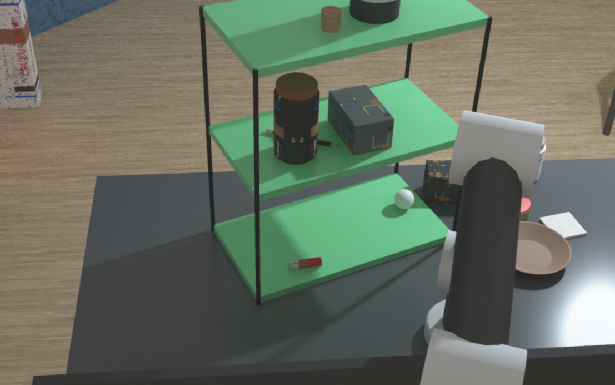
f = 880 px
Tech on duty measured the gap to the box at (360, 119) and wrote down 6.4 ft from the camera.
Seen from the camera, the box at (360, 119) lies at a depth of 6.4 ft.
